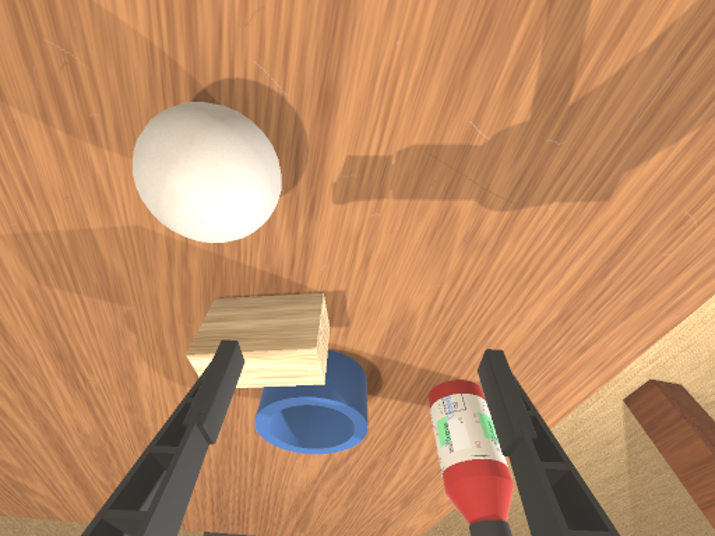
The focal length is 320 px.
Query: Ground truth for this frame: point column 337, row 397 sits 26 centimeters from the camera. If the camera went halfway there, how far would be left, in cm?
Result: 13 centimeters
